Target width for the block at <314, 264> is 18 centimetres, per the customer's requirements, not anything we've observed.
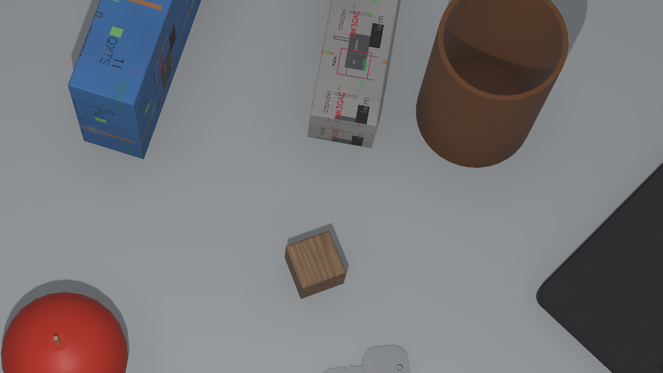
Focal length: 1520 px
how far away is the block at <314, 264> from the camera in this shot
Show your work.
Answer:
Real size ≈ 3.1 cm
Edge pixels: (290, 273), (339, 255)
Apparent size = sqrt((339 - 290)^2 + (273 - 255)^2) = 52 px
Distance from the camera = focal length * real size / apparent size = 1520 * 3.1 / 52 = 90.6 cm
